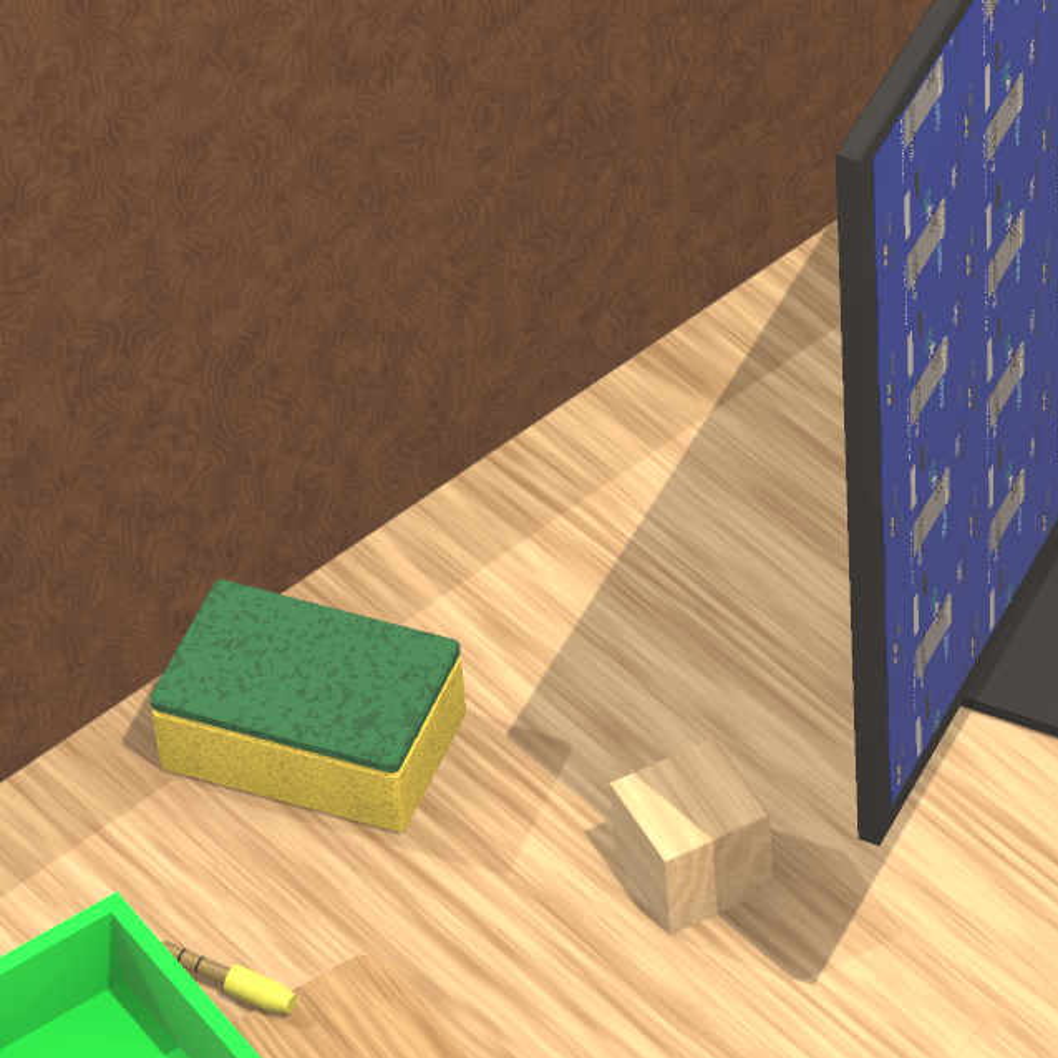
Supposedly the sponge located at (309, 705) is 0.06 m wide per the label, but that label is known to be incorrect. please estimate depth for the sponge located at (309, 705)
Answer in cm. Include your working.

True span ≈ 7.2 cm
Edges: (282, 799), (333, 608)
Span in the image = √((333 - 282)² + (799 - 608)²) = 198 px
Focal length ≈ 6550 px
Distance from the camera = focal length · true span / span in the image = 6550 · 7.2 / 198 = 238.2 cm
